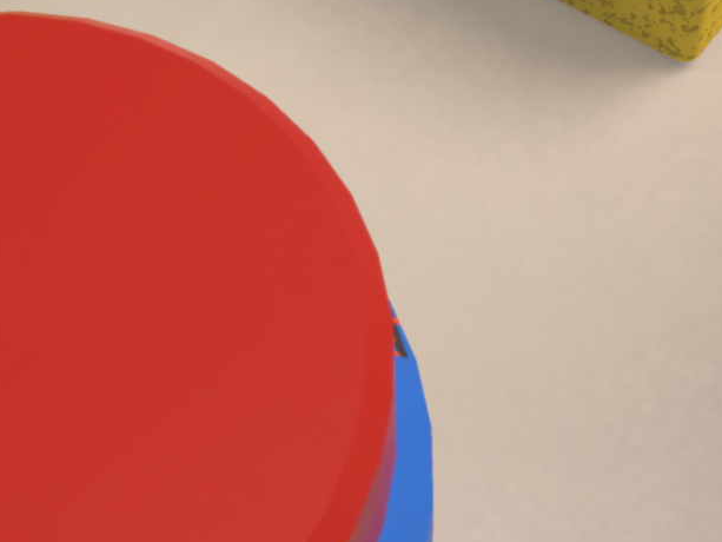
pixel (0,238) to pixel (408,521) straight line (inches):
1.5
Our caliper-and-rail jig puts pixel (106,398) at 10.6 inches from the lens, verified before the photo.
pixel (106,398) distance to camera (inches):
10.6
